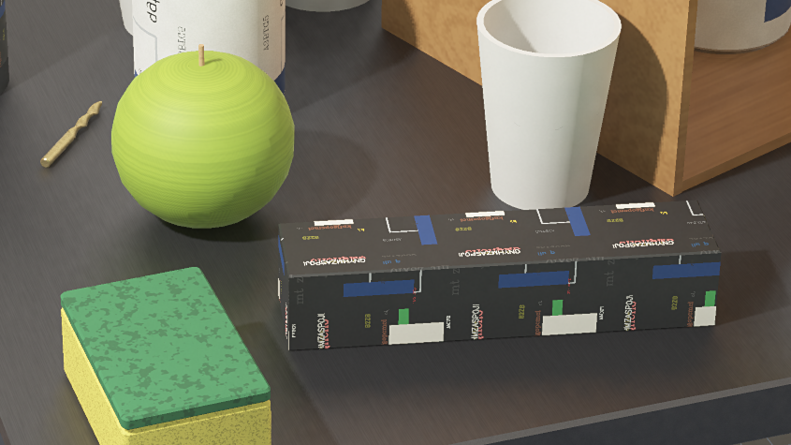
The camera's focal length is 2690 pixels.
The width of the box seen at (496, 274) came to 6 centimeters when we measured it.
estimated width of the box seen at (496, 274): 6 centimeters
